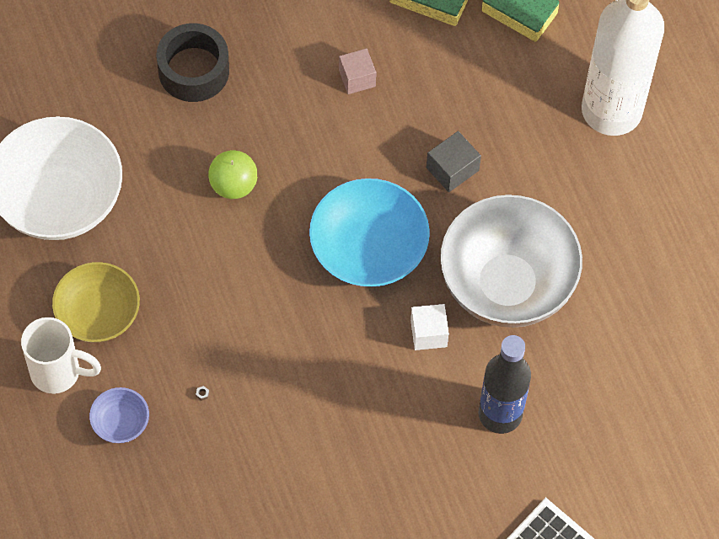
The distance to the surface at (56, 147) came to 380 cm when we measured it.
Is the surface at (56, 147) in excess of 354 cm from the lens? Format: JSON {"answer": true}
